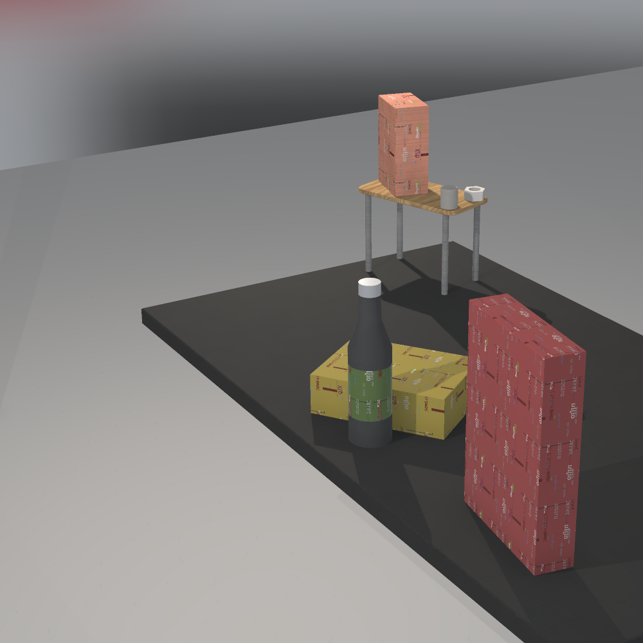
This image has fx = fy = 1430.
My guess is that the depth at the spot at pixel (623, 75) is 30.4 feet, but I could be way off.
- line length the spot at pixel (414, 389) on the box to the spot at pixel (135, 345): 8.4 feet
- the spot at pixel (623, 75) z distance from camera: 25 feet
